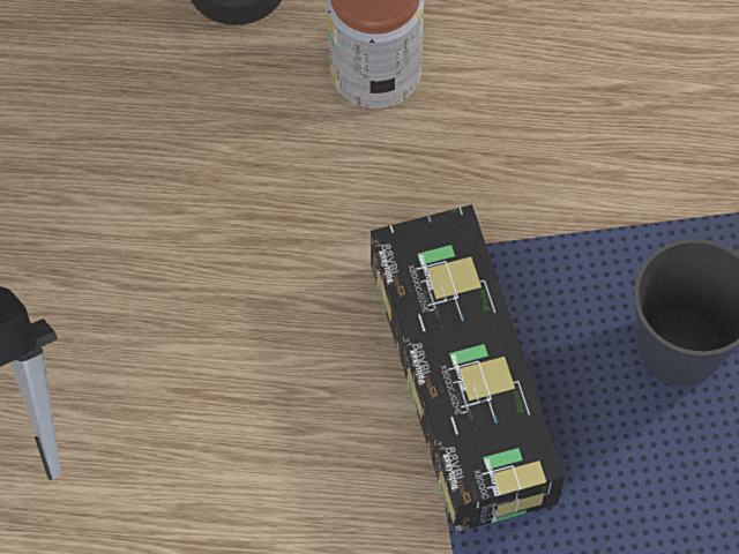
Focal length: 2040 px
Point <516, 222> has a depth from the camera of 5 ft.
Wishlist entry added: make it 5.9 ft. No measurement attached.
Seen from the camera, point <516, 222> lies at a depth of 5 ft.
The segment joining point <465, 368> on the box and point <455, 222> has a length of 0.4 ft.
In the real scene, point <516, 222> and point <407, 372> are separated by 0.5 ft, point to point.
